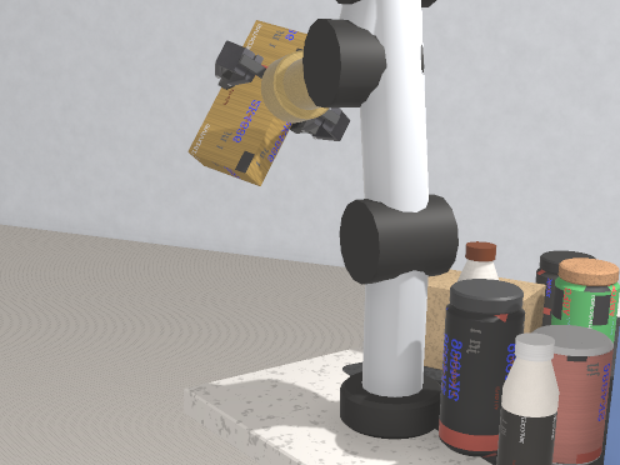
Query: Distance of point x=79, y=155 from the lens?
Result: 171 inches
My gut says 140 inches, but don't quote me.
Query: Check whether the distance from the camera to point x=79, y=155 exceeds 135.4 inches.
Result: yes
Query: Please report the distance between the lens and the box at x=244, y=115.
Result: 44.3 inches
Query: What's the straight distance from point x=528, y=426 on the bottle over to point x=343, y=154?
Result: 124.4 inches
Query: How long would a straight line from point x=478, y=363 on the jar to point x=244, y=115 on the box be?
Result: 17.7 inches
